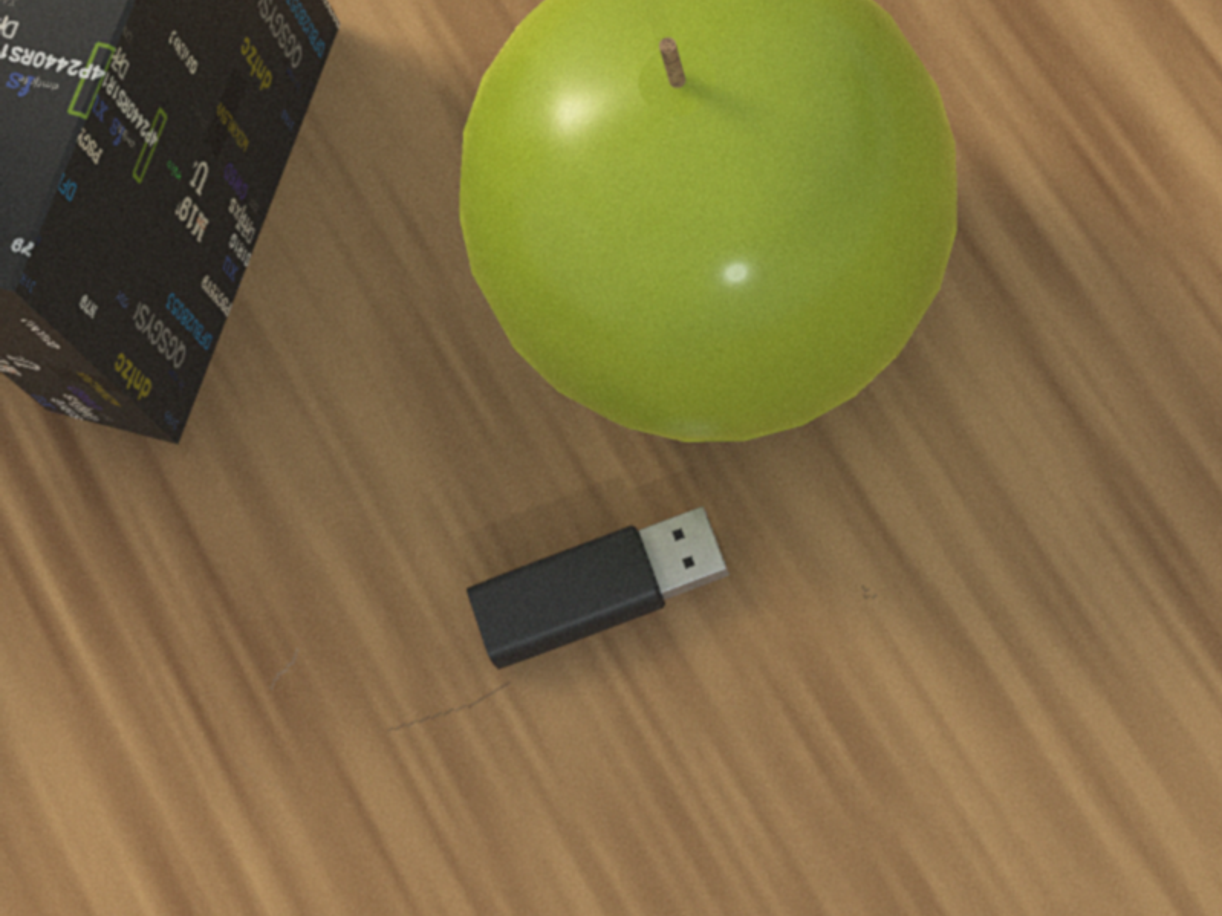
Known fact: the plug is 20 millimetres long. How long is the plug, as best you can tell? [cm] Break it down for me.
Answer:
True size = 2.0 cm (from the question)
Answer: 2.0 cm
